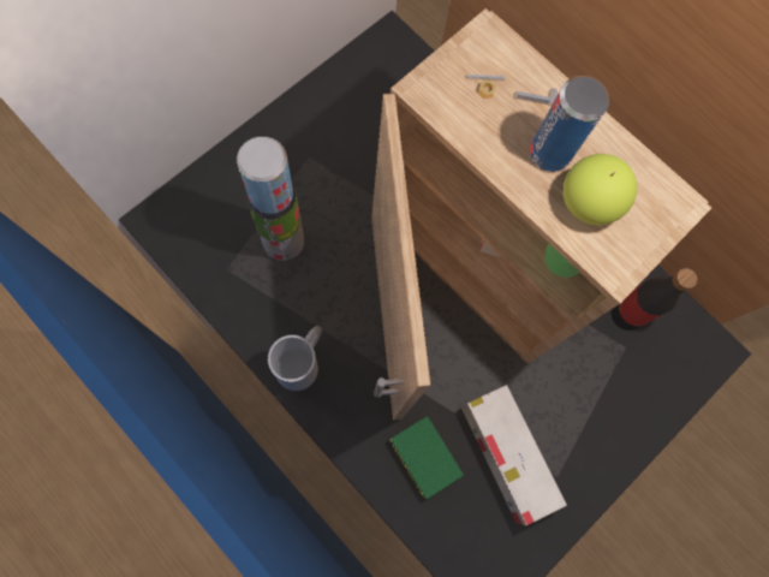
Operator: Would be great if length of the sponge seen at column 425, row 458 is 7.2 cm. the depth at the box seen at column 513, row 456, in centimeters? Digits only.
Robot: 111.8
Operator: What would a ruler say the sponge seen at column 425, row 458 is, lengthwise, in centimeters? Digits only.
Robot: 11.1
